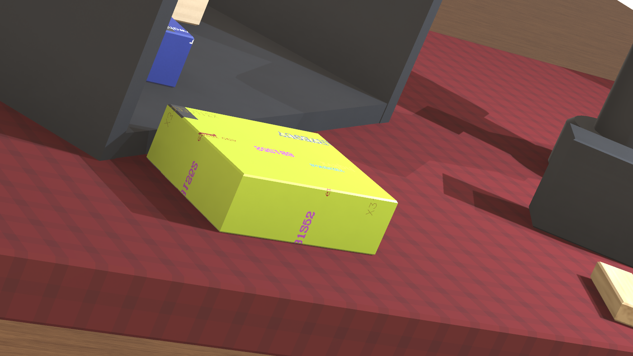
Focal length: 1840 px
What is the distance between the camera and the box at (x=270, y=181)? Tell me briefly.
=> About 807 millimetres from the camera.
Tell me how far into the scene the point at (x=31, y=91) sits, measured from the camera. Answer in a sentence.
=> It's 844 millimetres away.
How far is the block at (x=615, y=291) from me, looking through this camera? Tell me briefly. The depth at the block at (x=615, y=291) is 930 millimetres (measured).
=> 930 millimetres.
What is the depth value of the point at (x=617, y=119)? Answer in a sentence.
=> It's 1132 millimetres away.
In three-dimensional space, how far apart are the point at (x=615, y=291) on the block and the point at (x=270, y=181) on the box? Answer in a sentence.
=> It comes to 217 millimetres.
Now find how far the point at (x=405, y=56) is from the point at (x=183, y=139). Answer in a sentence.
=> It comes to 276 millimetres.
